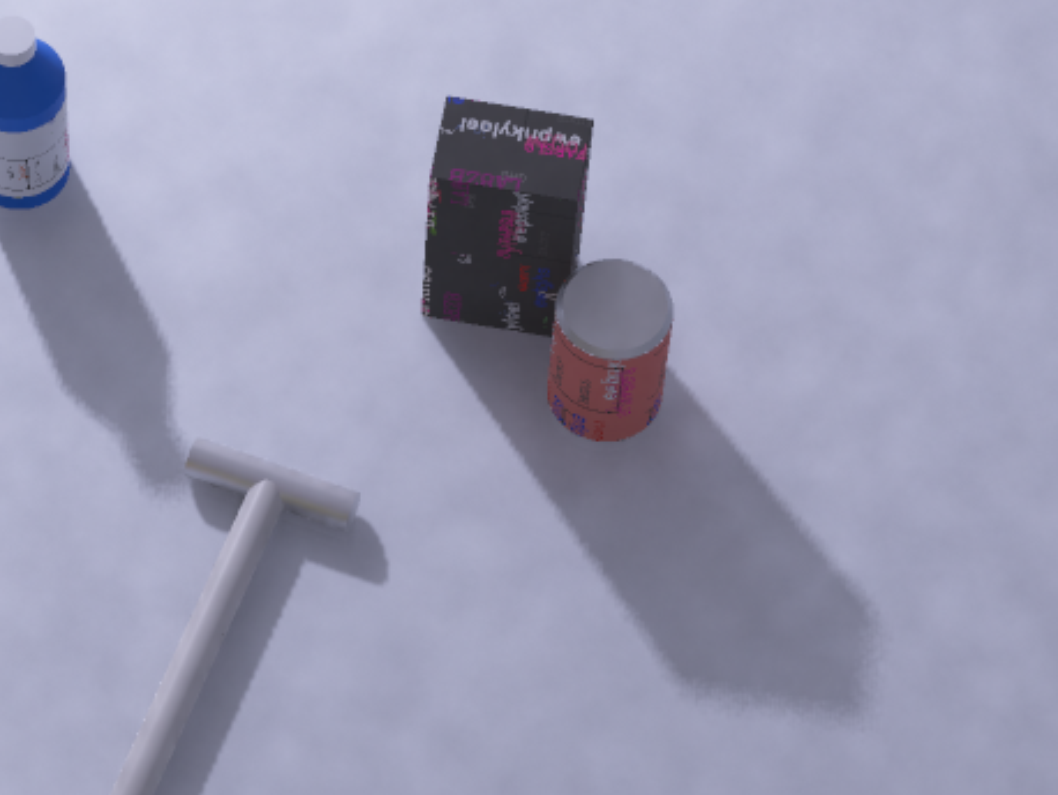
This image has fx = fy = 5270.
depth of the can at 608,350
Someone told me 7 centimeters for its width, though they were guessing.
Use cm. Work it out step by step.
True size ≈ 7.1 cm
Edge pixels: (553, 344), (666, 356)
Apparent size = √((666 - 553)² + (356 - 344)²) = 114 px
Depth = focal length · true size / apparent size = 5270 · 7.1 / 114 = 328.2 cm
